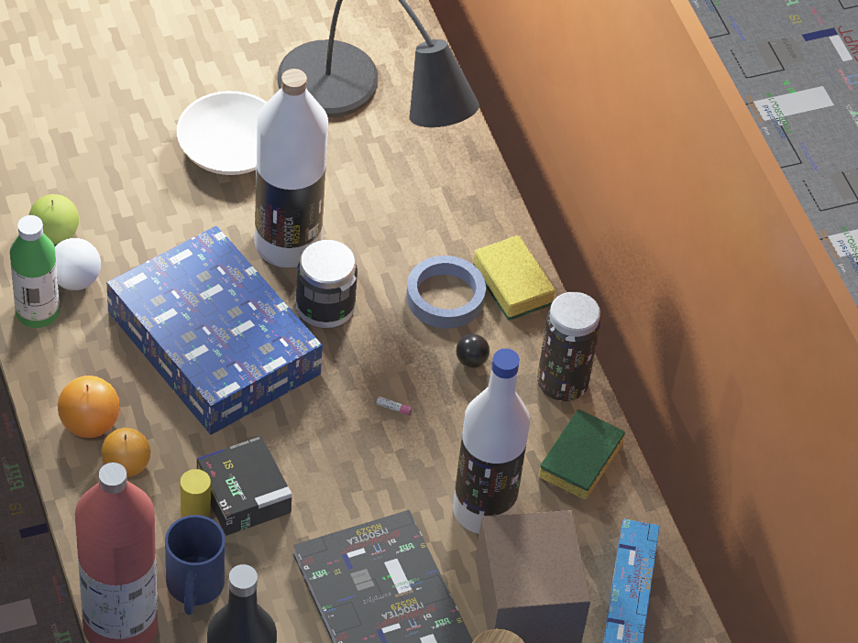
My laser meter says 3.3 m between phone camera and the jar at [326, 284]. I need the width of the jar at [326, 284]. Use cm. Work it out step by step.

Depth ≈ 330.0 cm, as given
Edge pixels: (296, 283), (356, 283)
Size in pixels = 356 - 296 = 60 px
Focal length ≈ 2670 px
Actual size = depth · size in pixels / focal length = 330.0 · 60 / 2670 = 7.4 cm
